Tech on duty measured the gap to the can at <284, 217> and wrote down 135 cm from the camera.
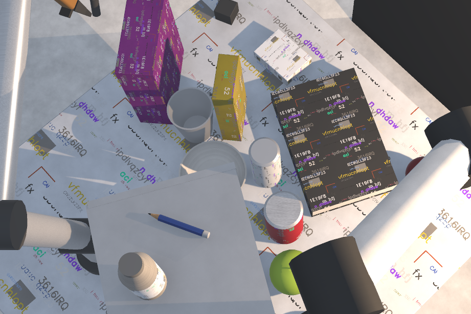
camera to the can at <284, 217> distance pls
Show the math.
Distance = 135.0 cm (from the question)
So the depth is 135.0 cm.
